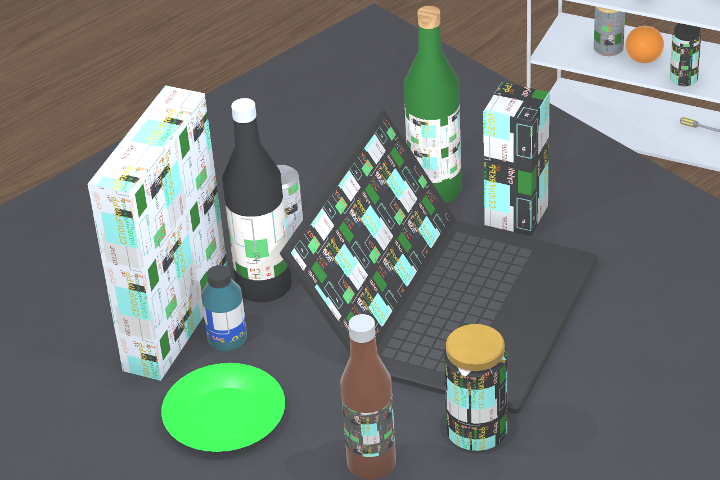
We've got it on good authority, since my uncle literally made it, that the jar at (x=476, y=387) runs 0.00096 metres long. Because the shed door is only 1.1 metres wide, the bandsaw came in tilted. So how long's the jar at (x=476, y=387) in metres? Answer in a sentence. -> That 0.00096 metres doesn't fit this picture. I'd estimate 0.16 metres.
